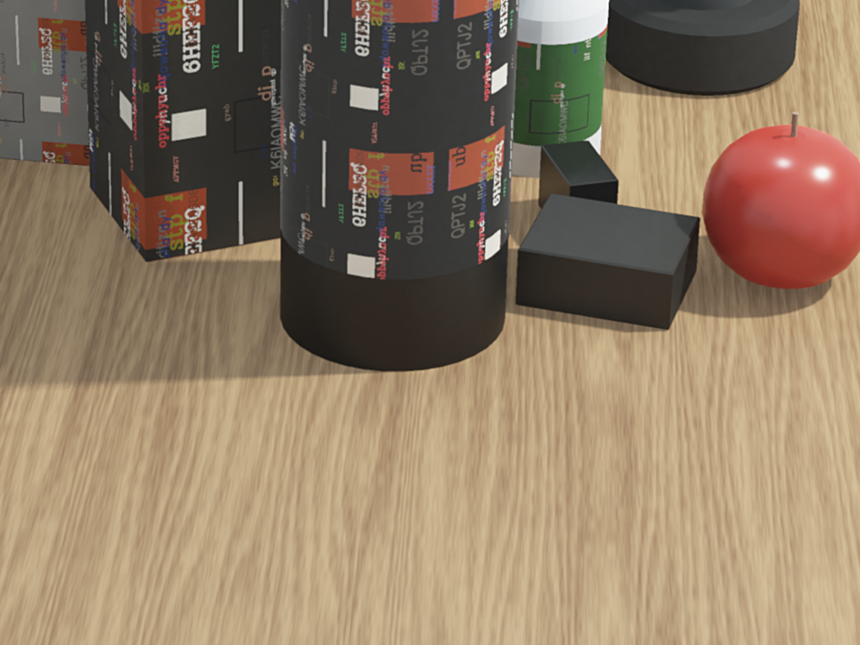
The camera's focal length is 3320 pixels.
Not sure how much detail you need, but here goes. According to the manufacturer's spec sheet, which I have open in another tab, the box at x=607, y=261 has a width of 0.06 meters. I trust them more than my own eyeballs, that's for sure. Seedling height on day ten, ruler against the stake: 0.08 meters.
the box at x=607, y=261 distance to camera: 1.06 meters.
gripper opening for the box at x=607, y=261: 0.06 meters.
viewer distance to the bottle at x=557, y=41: 1.13 meters.
